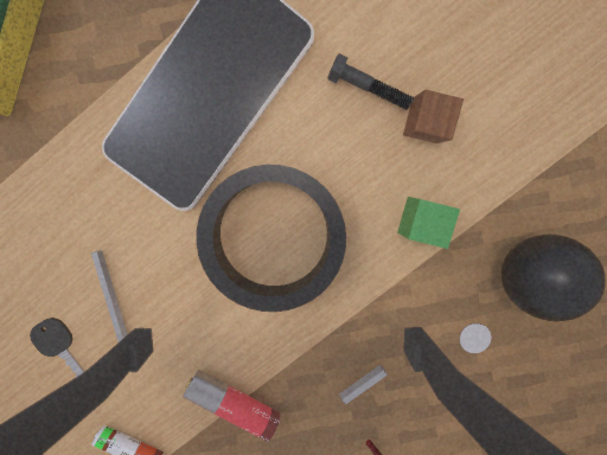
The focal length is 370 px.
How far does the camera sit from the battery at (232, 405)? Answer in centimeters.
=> About 25.9 cm.
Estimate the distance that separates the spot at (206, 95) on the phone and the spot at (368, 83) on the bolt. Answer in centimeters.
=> Close to 10.5 cm.
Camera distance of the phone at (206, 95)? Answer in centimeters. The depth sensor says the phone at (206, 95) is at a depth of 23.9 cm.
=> It's 23.9 cm, as stated.
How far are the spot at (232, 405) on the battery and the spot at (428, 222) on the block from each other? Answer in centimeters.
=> I get 18.6 cm.
